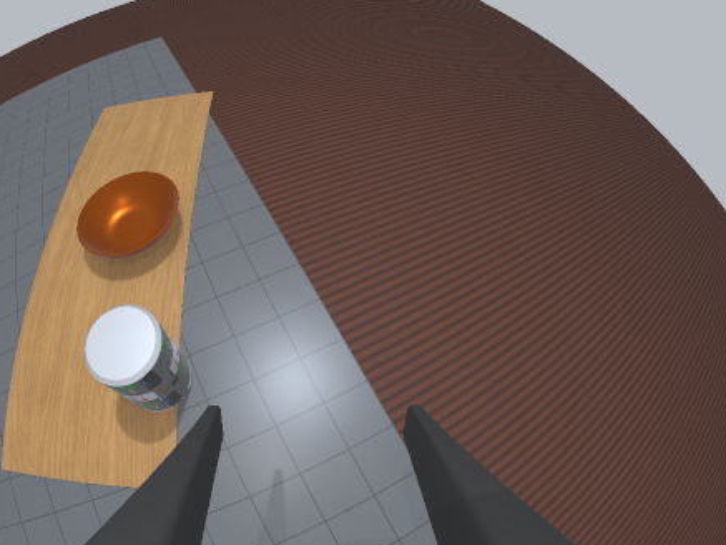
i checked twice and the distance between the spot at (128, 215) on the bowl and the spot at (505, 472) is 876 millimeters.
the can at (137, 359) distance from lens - 178 millimeters.
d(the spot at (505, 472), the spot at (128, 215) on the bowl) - 876 millimeters.
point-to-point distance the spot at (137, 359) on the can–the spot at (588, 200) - 1613 millimeters.
